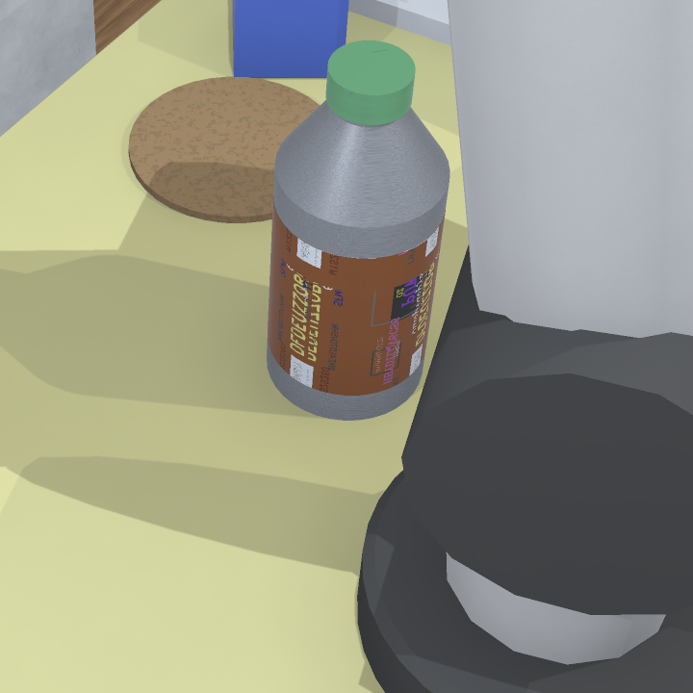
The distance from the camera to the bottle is 24.2 inches.
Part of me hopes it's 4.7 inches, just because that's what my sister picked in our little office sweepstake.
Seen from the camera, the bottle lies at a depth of 24.2 inches.
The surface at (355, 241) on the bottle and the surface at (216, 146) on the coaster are 7.5 inches apart.
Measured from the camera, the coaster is 31.1 inches away.
